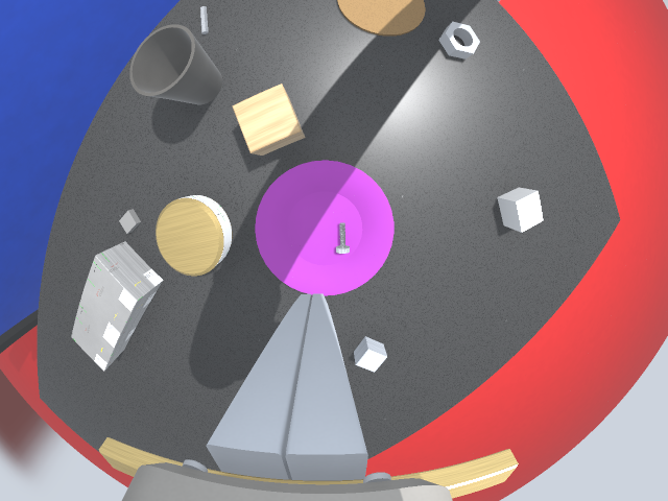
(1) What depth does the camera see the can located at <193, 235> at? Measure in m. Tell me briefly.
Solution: Close to 0.253 meters.
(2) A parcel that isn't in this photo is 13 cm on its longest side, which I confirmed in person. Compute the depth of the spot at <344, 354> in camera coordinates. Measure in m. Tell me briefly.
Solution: The spot at <344, 354> sits about 0.34 meters away.
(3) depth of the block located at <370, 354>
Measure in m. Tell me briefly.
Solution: 0.308 meters, roughly.
